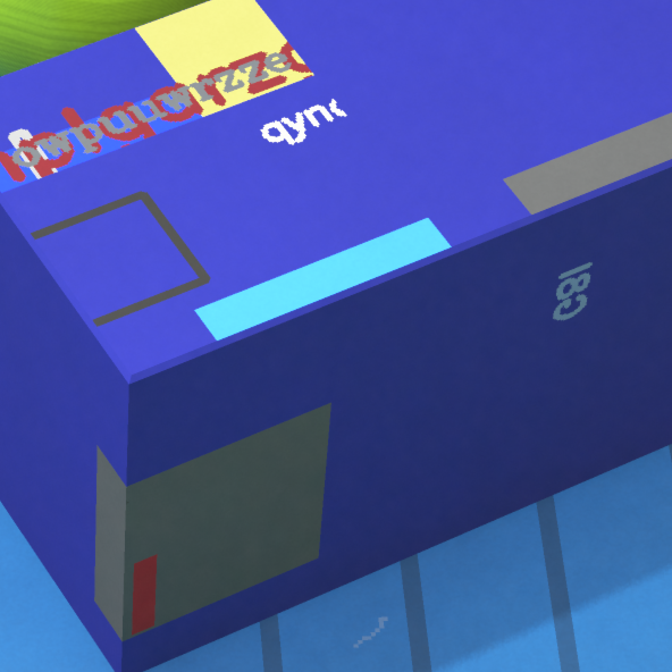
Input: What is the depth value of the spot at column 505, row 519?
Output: ~67.6 cm
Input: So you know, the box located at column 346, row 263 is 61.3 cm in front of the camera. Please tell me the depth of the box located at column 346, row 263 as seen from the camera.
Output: 61.3 cm
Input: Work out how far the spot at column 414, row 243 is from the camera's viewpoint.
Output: ~61.6 cm
